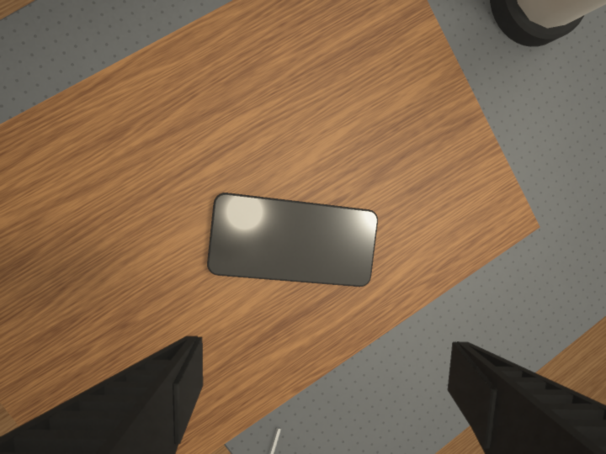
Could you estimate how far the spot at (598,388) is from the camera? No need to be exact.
In camera coordinates, the spot at (598,388) has a depth of 153 cm.

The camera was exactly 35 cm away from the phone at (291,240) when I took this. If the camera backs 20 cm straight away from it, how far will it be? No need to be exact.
That comes to 55 cm.

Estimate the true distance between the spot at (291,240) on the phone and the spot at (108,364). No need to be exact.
Straight-line distance, the spot at (291,240) on the phone to the spot at (108,364): 18 cm.

